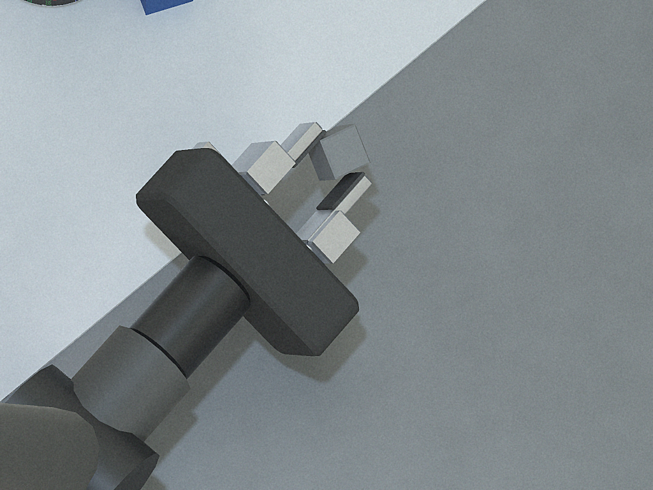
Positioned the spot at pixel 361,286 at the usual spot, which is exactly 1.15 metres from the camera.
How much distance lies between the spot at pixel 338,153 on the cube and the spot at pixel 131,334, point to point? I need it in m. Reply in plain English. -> 0.11 metres
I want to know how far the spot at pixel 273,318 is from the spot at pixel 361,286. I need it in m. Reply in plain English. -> Straight line: 0.08 metres.
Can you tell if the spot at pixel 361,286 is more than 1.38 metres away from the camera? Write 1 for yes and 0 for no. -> 0
